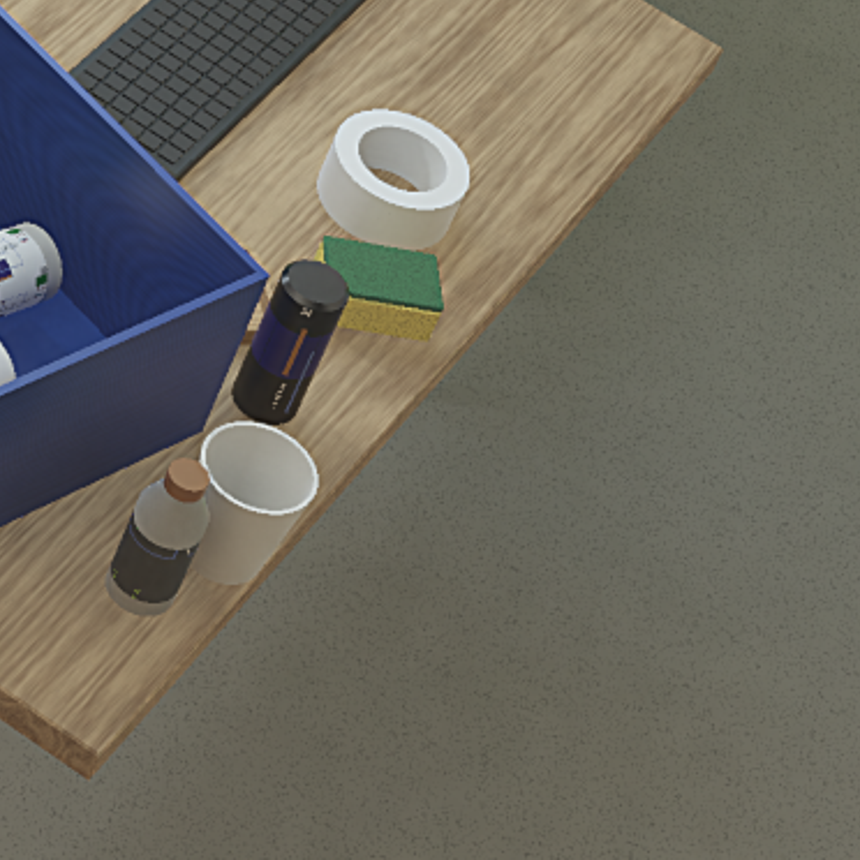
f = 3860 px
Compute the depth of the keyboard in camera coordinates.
324cm

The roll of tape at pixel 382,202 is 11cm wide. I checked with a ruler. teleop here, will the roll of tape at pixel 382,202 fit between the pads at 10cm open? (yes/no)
no

